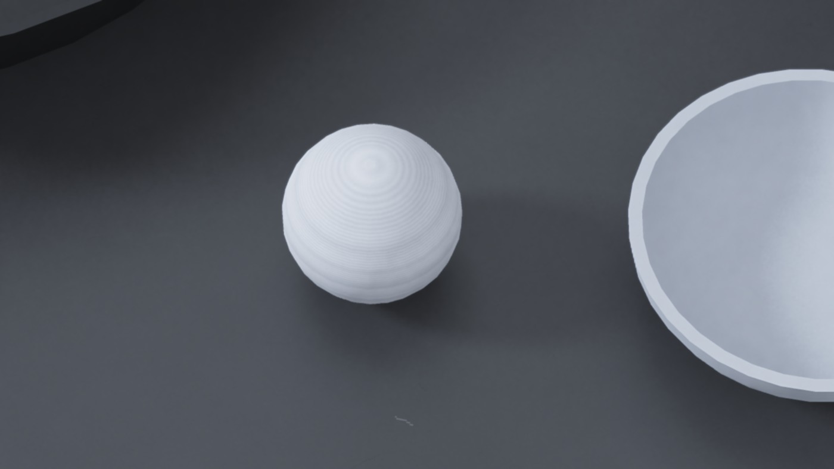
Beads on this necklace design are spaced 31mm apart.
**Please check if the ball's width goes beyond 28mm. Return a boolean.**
true

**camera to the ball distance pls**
Close to 620mm.

